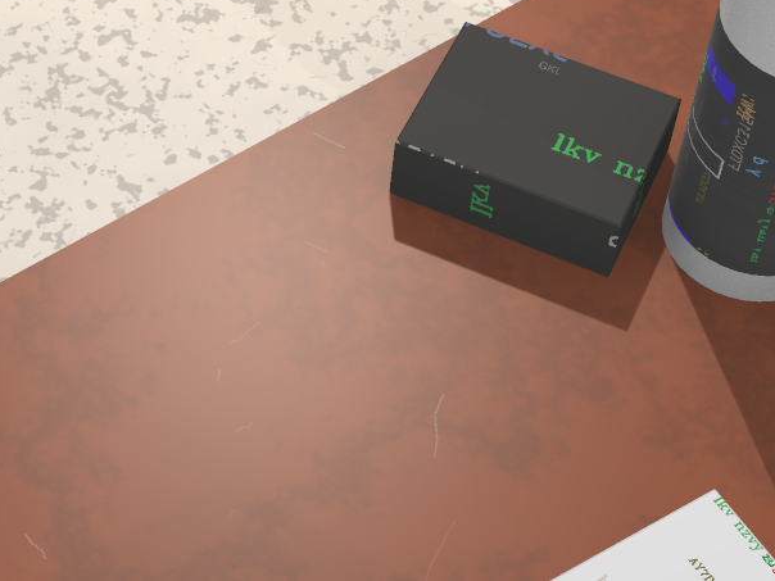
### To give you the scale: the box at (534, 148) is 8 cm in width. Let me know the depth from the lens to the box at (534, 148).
About 71.4 cm

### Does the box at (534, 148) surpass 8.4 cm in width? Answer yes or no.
No

